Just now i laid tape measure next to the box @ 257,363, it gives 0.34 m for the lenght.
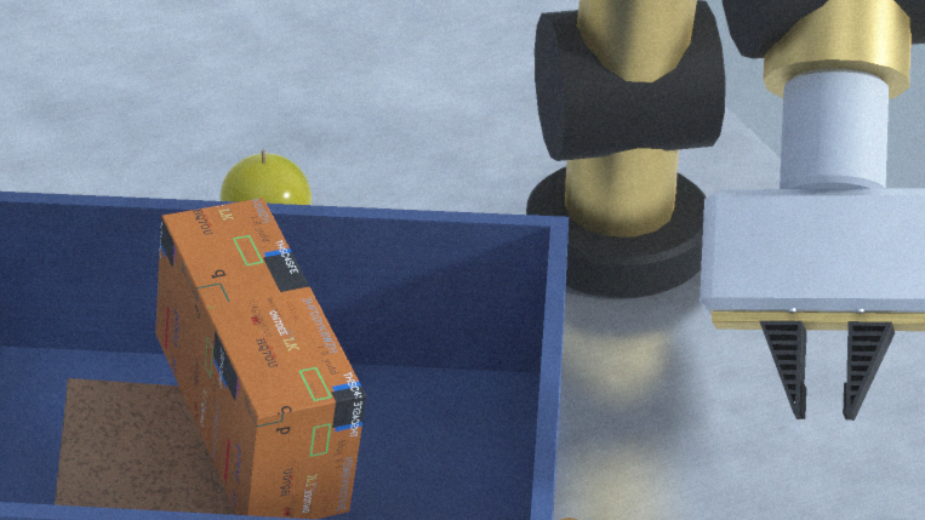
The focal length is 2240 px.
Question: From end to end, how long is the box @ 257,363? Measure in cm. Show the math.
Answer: True size ≈ 34.0 cm (given)
So the length is 34.0 cm.
